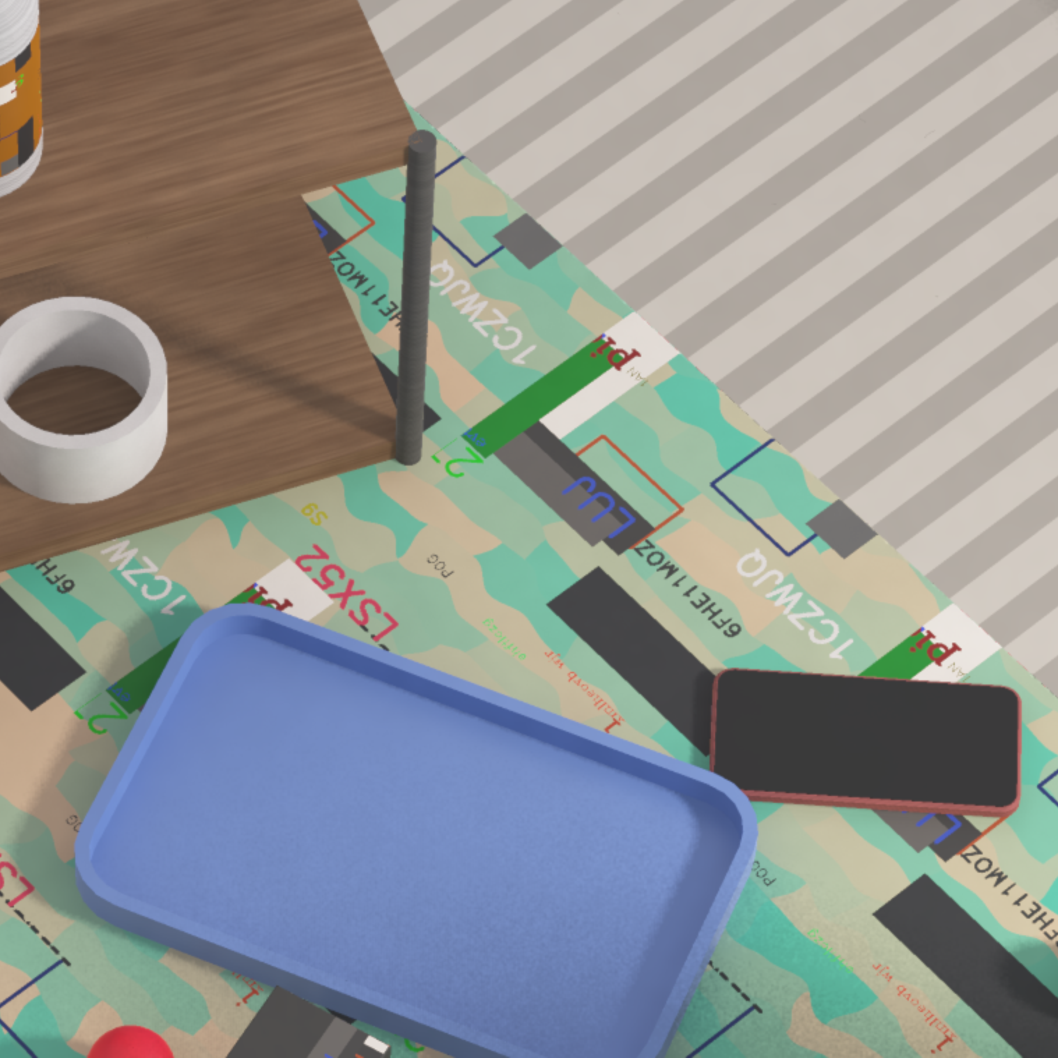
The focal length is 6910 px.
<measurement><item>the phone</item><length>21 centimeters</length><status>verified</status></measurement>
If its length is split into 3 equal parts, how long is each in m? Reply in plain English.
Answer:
That would be 0.07 m.
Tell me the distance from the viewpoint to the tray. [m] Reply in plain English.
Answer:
The camera is 4.64 m from the tray.
